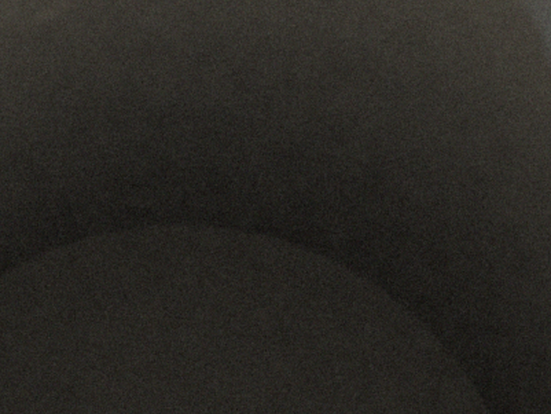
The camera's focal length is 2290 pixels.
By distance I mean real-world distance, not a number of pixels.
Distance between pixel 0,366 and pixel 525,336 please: 63 millimeters
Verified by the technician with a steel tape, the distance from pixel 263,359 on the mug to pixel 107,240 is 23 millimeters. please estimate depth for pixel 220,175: 250 millimeters
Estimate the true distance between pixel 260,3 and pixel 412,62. 15 millimeters
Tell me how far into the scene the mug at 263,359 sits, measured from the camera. 267 millimeters
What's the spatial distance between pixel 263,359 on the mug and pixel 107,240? 23 millimeters
